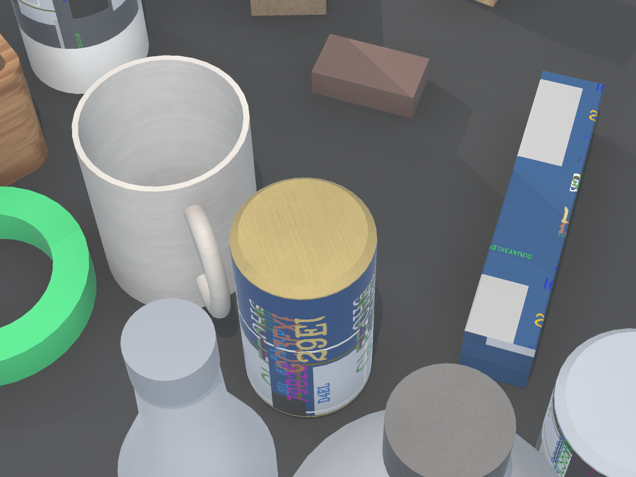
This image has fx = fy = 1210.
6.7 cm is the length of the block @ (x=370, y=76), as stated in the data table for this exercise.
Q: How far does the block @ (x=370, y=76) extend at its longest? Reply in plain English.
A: It's 6.7 cm, as stated.
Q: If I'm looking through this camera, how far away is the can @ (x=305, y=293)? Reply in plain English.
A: The depth is 52.3 cm.
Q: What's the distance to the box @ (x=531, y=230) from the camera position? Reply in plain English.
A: Depth: 63.4 cm.
